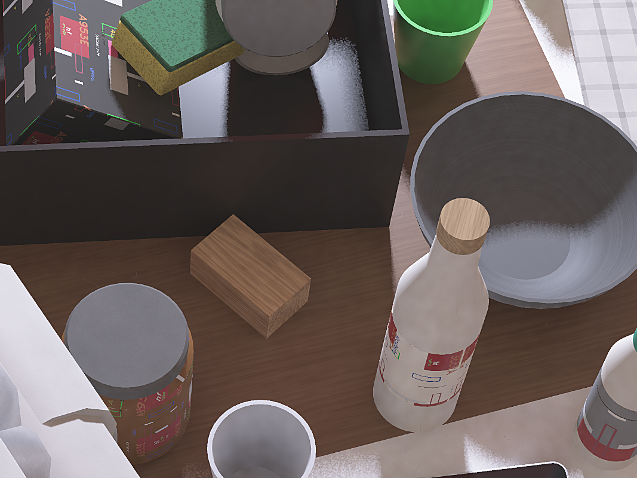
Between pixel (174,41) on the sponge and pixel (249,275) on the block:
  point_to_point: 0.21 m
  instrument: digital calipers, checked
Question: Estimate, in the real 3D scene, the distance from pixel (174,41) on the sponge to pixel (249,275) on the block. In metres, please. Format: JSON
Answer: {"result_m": 0.21}

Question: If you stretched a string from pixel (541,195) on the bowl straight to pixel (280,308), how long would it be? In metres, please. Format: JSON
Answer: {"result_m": 0.283}

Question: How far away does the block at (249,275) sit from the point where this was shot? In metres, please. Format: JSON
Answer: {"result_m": 1.524}

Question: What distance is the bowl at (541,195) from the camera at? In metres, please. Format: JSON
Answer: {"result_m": 1.634}

